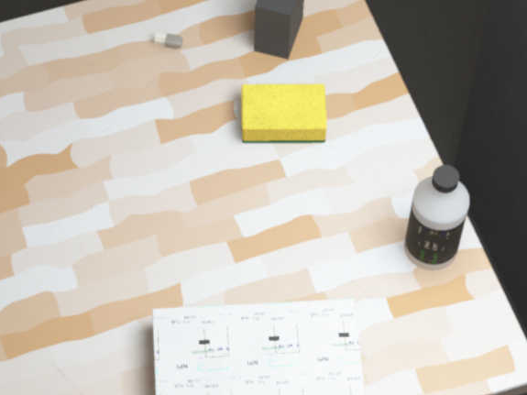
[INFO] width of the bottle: 0.06 m
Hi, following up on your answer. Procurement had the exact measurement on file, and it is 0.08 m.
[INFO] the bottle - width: 0.08 m
